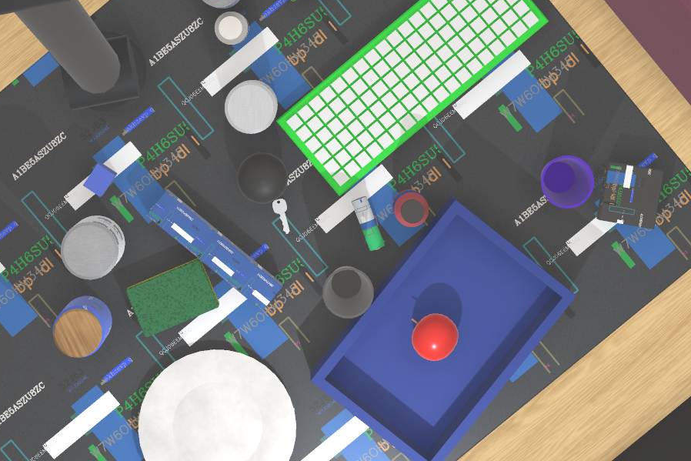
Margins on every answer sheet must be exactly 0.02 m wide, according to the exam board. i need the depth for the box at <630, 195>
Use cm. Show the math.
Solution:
Actual size ≈ 7.7 cm
Edge pixels: (601, 190), (658, 199)
Apparent size = √((658 − 601)² + (199 − 190)²) = 58 px
Focal length ≈ 2180 px
Depth = focal length × actual size / apparent size = 2180 × 7.7 / 58 = 289.4 cm
